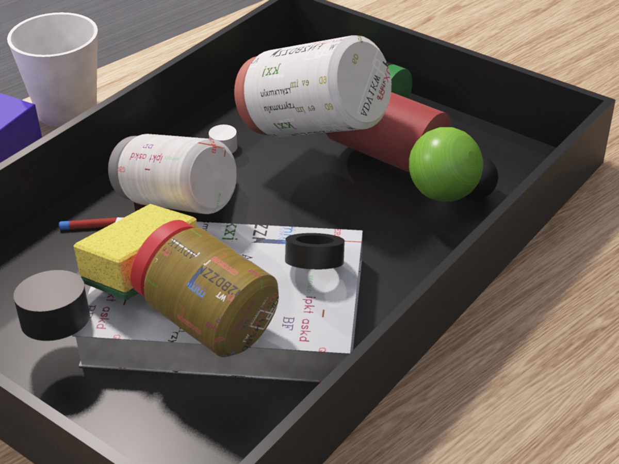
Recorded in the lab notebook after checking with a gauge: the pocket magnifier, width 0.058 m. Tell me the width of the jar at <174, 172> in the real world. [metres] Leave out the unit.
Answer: 0.062
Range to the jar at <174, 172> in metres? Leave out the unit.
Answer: 0.9
